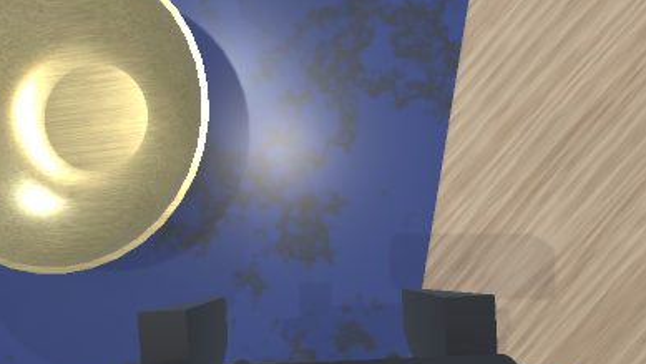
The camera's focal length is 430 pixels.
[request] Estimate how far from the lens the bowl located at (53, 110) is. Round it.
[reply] roughly 23cm
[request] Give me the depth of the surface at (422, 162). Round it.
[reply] roughly 23cm
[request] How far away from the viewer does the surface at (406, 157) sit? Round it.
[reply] roughly 23cm
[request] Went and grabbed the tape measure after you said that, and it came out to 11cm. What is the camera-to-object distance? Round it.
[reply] 11cm
